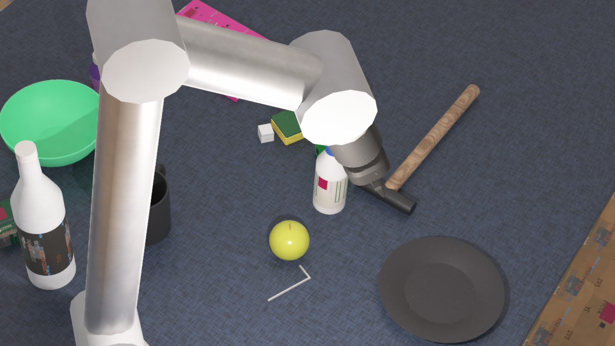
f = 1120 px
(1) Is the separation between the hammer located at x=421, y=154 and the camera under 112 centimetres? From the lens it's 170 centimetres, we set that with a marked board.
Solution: no
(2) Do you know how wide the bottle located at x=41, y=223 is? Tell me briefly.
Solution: 6 centimetres
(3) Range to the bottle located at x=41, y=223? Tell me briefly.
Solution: The depth is 142 centimetres.
